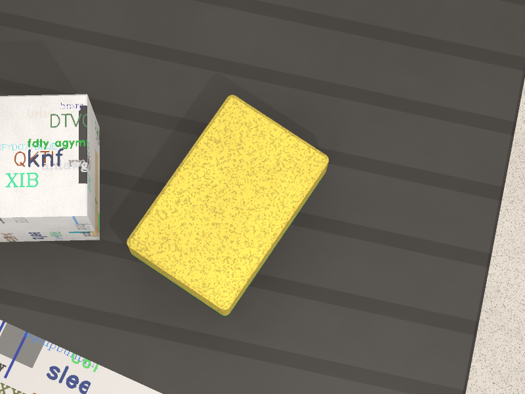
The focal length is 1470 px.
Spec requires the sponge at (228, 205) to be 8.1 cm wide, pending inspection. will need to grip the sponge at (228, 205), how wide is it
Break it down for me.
Distance from the camera ≈ 82.5 cm
Edges: (176, 169), (280, 240)
Apparent size = sqrt((280 - 176)^2 + (240 - 169)^2) = 126 px
True size = distance from the camera * apparent size / focal length = 82.5 * 126 / 1470 = 7.1 cm
